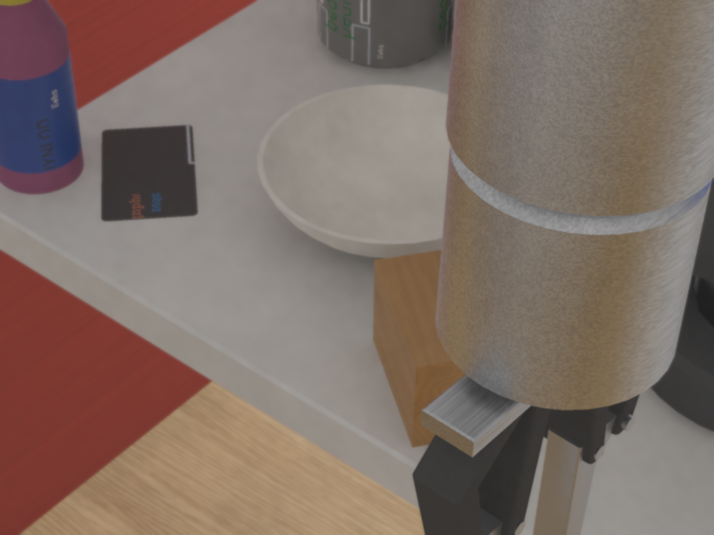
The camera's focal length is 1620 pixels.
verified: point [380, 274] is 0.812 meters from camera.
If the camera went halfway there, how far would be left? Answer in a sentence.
That comes to 0.406 meters.

